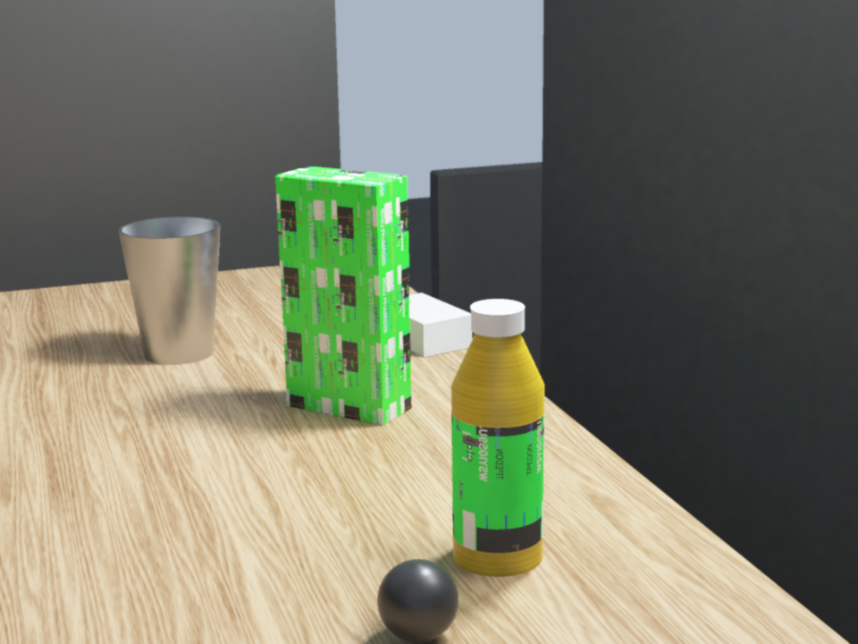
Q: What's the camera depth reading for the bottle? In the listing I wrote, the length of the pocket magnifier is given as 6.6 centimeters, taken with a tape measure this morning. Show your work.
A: Actual span ≈ 15.9 cm
Edges: (497, 300), (497, 576)
Apparent span = 576 − 300 = 276 px
Focal length ≈ 1340 px
Distance from the camera = focal length × actual span ÷ apparent span = 1340 × 15.9 ÷ 276 = 77.2 cm
